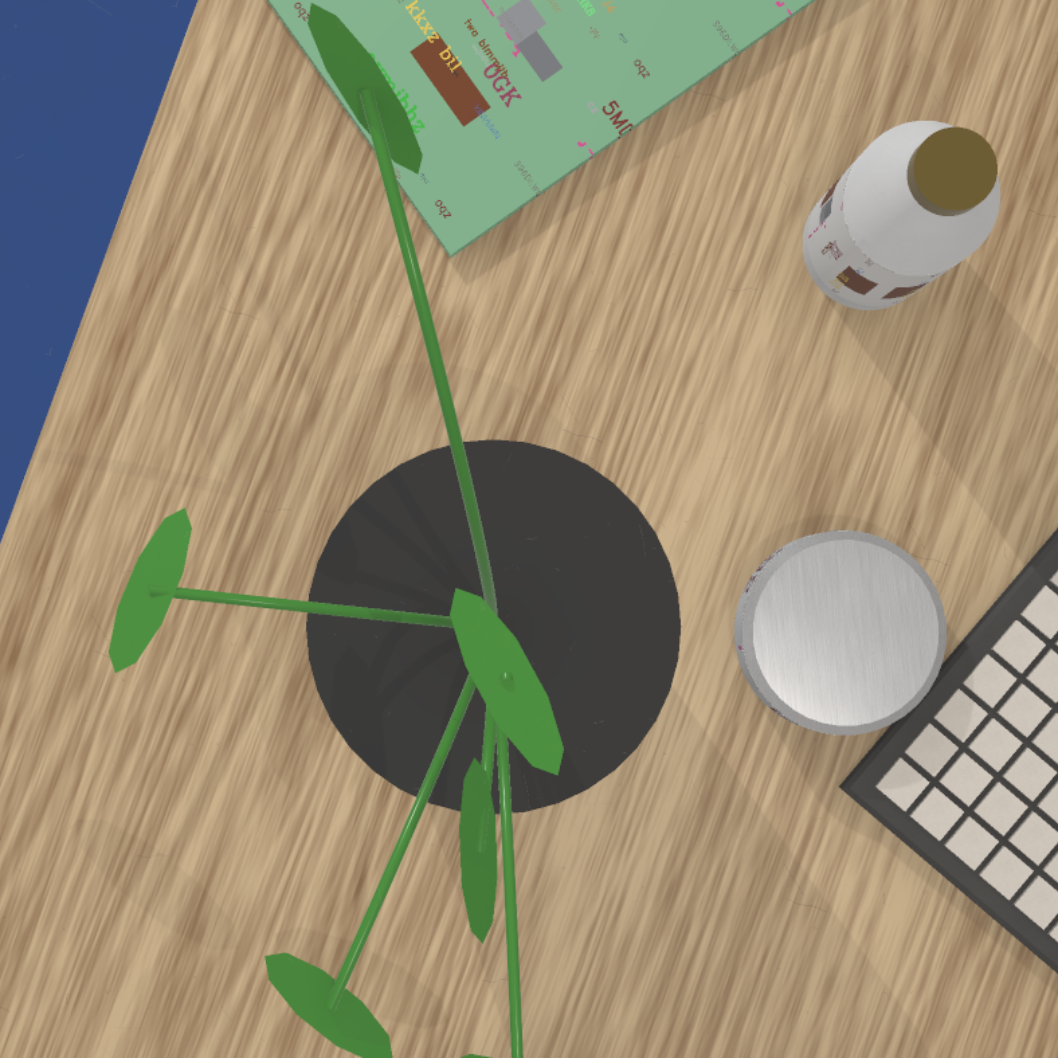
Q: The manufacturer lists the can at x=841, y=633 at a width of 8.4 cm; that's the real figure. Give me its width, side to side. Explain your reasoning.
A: True span = 8.4 cm (given)
Answer: 8.4 cm
